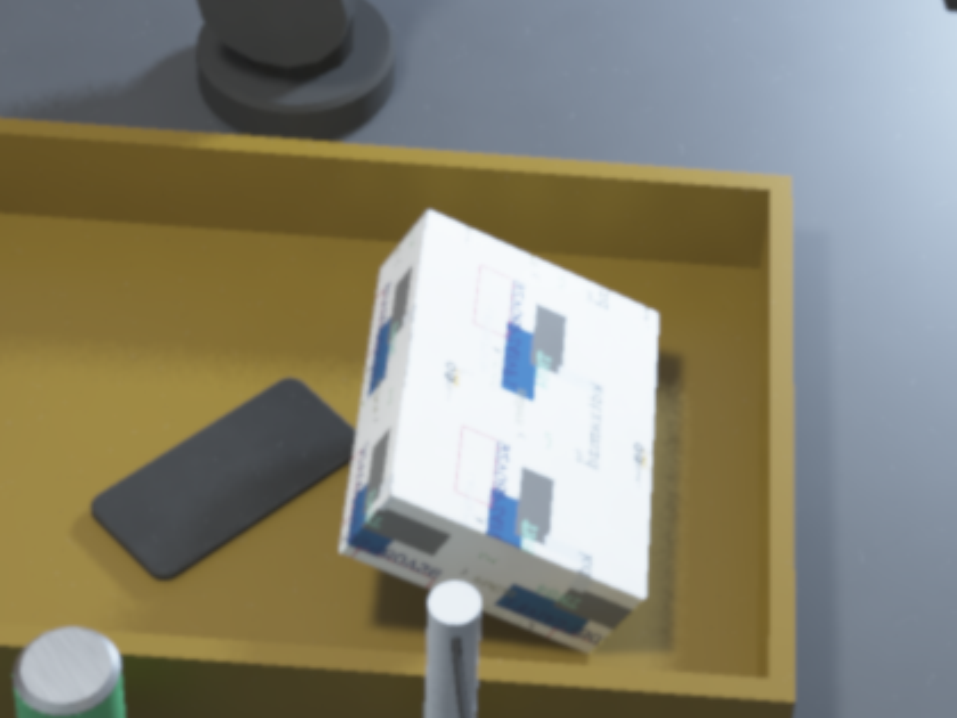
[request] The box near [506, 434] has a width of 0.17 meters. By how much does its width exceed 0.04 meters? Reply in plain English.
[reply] That would be 0.13 meters.
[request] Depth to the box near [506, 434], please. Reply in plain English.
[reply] The depth is 1.6 meters.
